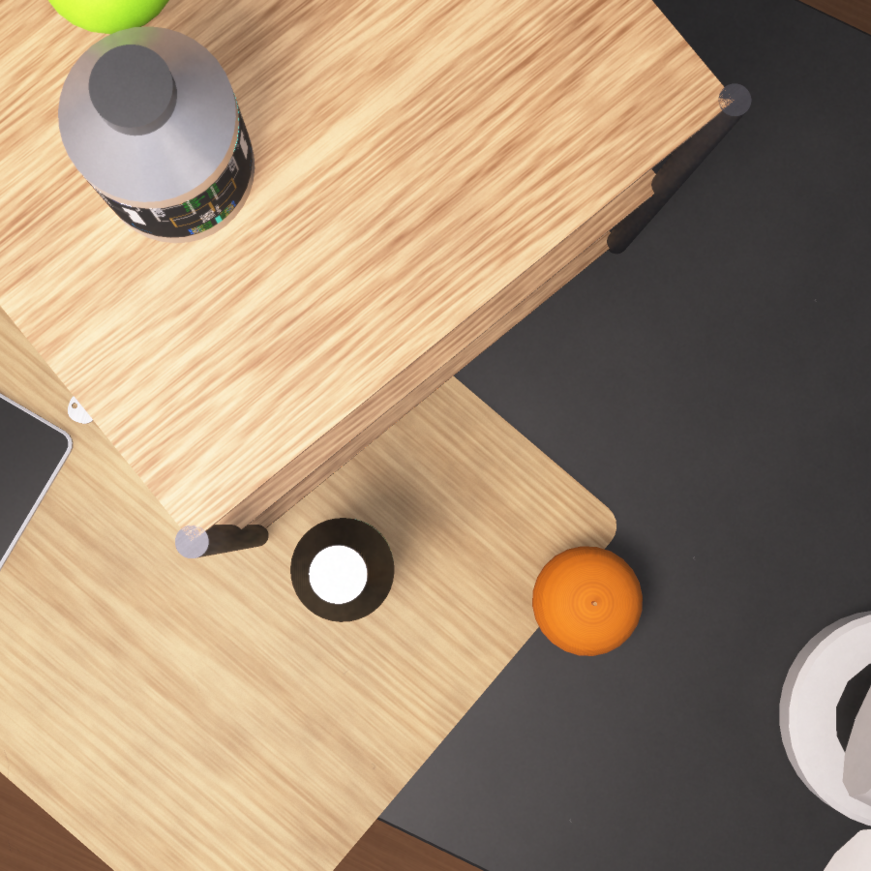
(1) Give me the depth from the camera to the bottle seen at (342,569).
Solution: 35.7 inches from the camera.
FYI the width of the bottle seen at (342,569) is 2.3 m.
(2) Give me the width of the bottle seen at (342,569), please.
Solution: 2.3 m can't be right. It looks like about 2.3 inches.
